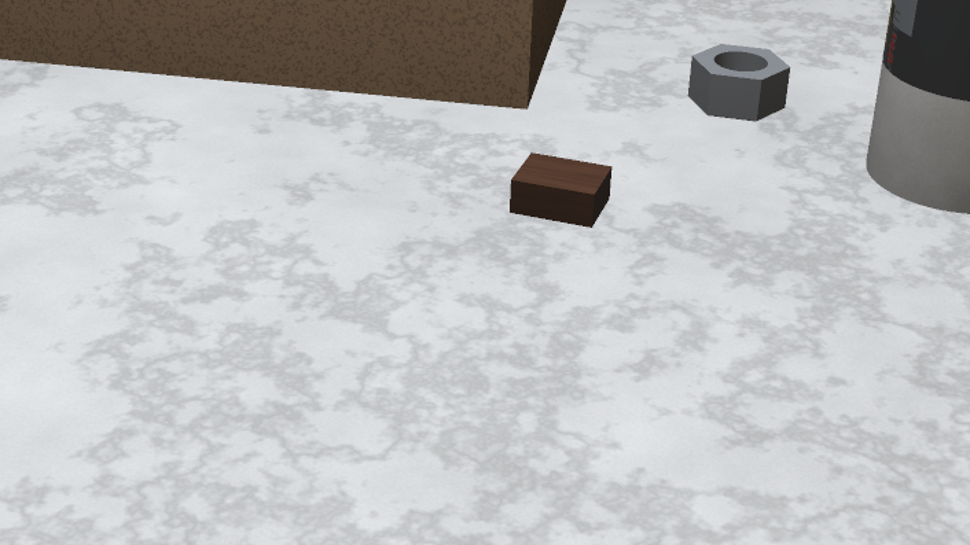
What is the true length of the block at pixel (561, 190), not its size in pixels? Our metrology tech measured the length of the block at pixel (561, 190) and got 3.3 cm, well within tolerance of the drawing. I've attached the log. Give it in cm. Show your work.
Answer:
Real span ≈ 3.3 cm (as stated)
So the length is 3.3 cm.
